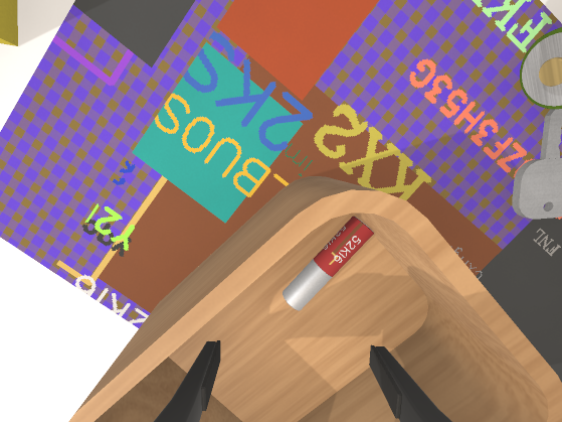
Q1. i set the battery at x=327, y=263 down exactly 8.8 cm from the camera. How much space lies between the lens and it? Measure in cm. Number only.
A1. 8.8

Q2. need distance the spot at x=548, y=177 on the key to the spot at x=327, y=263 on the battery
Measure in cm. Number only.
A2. 8.3

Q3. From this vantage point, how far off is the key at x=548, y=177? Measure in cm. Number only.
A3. 9.6

